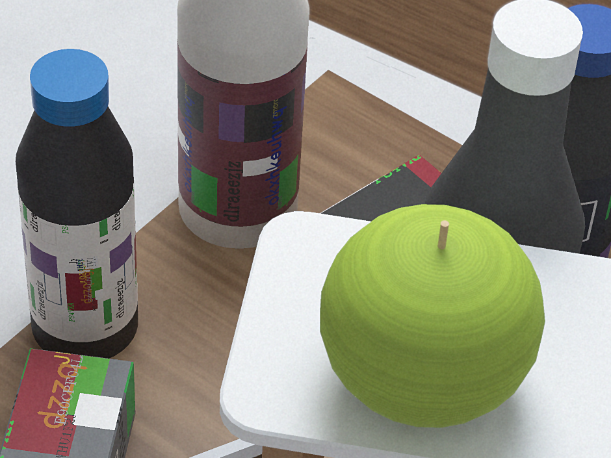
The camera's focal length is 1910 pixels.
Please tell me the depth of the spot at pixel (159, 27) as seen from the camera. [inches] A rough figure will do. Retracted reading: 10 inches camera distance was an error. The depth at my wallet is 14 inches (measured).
39 inches
